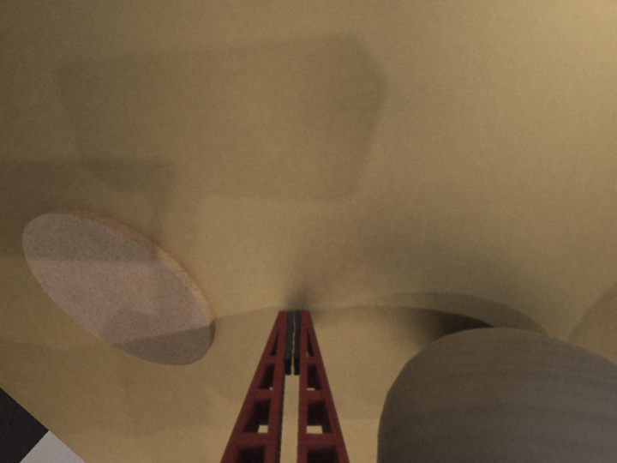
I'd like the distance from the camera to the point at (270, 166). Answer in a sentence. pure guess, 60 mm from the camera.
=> Seen from the camera, the point at (270, 166) lies at a depth of 73 mm.
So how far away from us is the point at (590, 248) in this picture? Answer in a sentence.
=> In camera coordinates, the point at (590, 248) has a depth of 64 mm.
